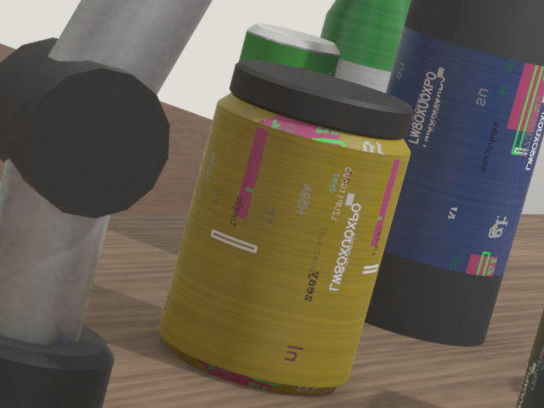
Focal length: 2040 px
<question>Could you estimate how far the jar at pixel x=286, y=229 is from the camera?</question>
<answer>874 mm</answer>
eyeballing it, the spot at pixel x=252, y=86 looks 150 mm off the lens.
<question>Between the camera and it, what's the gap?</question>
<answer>882 mm</answer>
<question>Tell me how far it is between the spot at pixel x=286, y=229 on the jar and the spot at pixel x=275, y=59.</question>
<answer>238 mm</answer>
